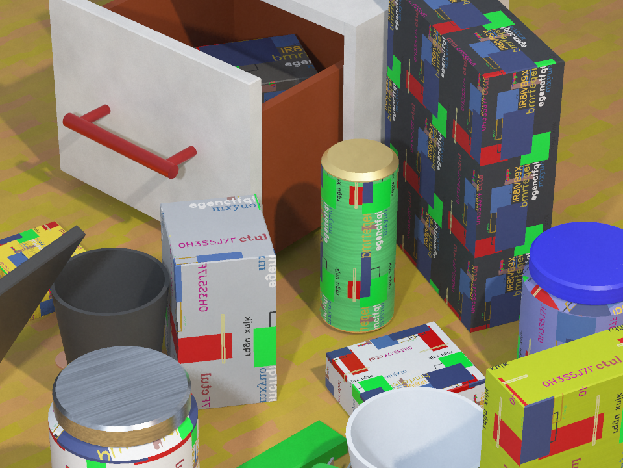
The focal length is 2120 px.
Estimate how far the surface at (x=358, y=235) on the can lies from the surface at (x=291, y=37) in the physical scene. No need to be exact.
28 cm
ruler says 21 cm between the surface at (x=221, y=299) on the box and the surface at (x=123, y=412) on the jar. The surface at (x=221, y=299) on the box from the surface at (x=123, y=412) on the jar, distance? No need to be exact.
21 cm
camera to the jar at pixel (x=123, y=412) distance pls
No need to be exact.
115 cm
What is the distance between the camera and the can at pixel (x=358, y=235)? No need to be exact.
142 cm
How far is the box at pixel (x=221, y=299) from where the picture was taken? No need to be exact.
135 cm
